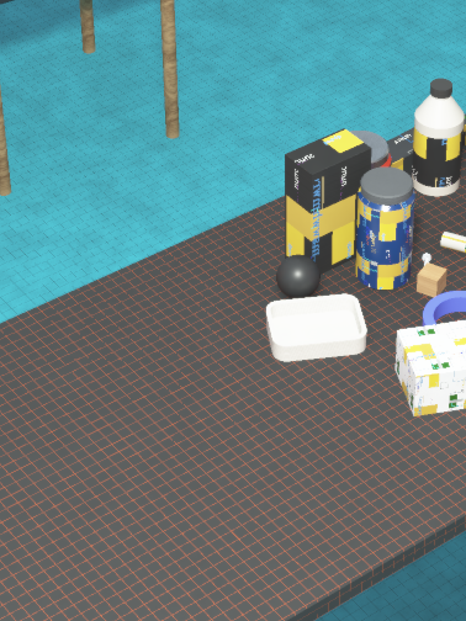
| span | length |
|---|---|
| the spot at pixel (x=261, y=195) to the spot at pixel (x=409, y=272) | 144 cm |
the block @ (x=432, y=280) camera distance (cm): 264
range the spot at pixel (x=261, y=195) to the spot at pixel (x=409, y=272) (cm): 144
